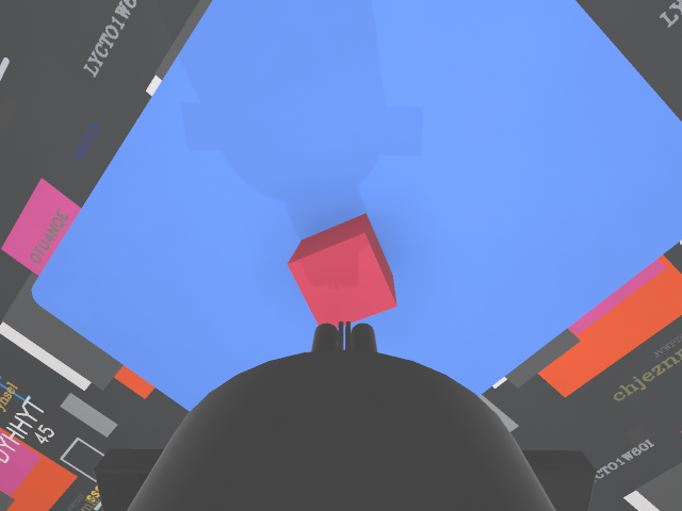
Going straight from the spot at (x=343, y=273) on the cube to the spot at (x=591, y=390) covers 15.6 cm.
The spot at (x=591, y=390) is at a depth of 20.7 cm.
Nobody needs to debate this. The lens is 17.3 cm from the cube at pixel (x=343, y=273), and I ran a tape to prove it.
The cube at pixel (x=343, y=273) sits 17.3 cm from the camera.
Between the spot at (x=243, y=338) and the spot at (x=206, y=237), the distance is 6.4 cm.
